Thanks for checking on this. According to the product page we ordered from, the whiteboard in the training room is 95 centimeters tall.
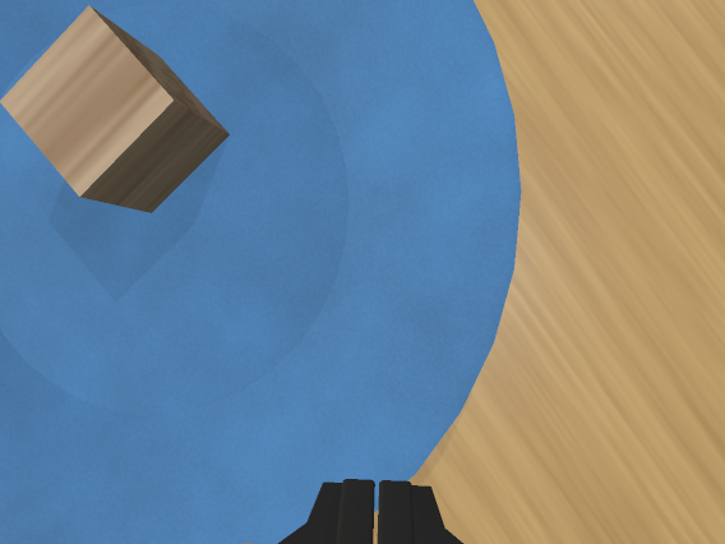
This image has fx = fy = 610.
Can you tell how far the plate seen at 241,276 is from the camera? The plate seen at 241,276 sits about 17.4 centimeters away.
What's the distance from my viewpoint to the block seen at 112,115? Approximately 14.6 centimeters.
